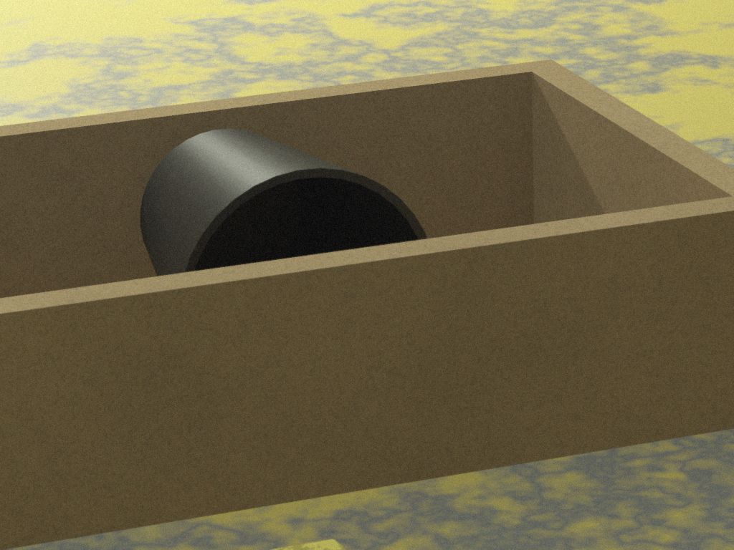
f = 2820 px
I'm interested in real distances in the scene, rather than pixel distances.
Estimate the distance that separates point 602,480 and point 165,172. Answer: Roughly 19.8 cm.
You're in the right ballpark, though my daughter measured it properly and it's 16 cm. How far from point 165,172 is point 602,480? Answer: 16 cm.
